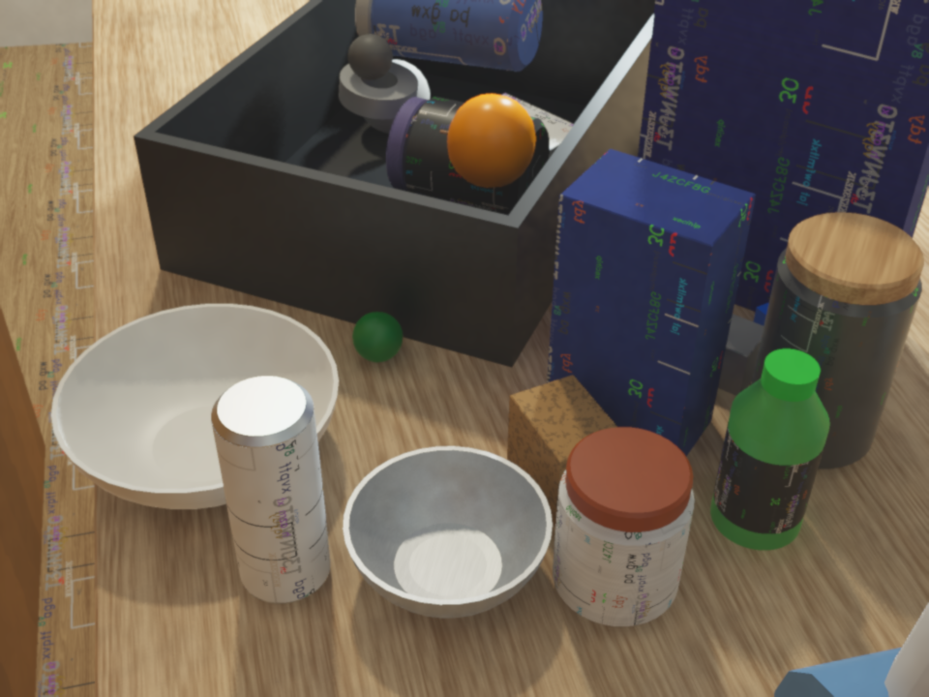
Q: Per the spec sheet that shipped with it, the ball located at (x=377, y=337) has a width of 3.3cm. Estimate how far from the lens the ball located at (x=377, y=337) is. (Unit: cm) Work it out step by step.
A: Actual size = 3.3 cm (your figure)
Opposite edges: (352, 336), (402, 336)
Size in pixels = 402 - 352 = 50 px
Focal length ≈ 1150 px
Distance from the camera = focal length × actual size / size in pixels = 1150 × 3.3 / 50 = 75.9 cm
